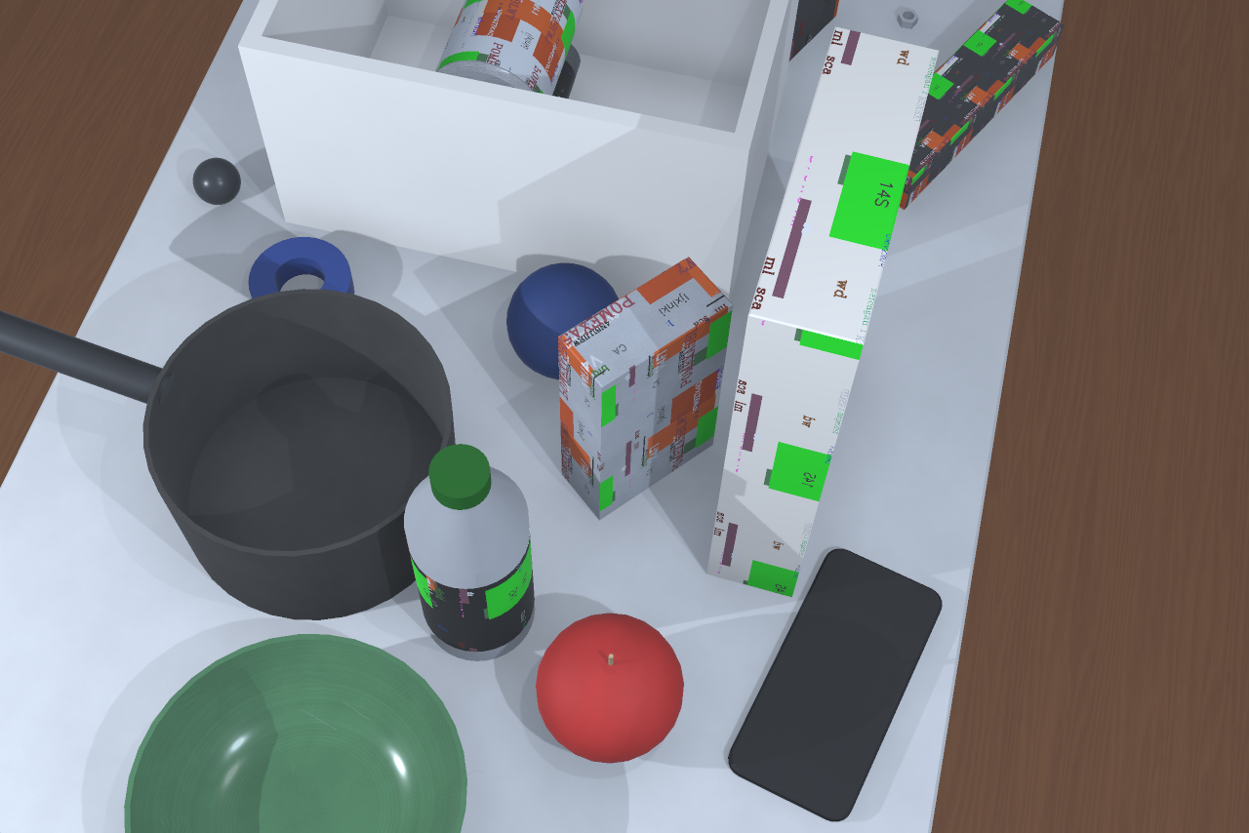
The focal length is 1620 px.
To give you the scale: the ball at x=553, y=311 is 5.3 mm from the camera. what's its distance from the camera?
Roughly 966 mm. The 5.3 mm figure must have the wrong number or unit.

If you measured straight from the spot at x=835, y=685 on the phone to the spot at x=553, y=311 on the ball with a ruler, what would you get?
273 mm

